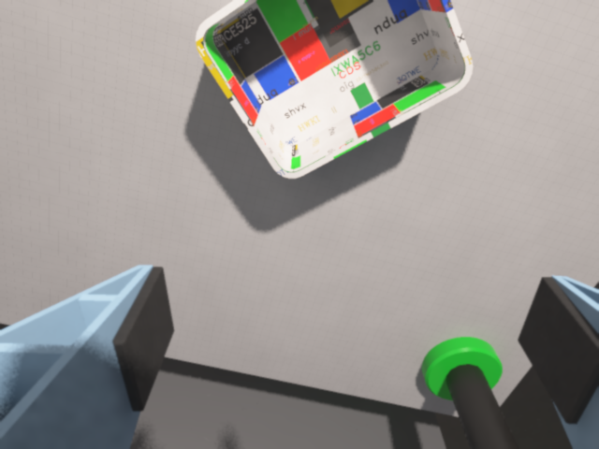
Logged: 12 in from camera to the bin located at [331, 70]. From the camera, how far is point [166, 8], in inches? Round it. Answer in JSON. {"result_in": 11}
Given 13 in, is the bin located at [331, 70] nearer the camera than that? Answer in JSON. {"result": true}
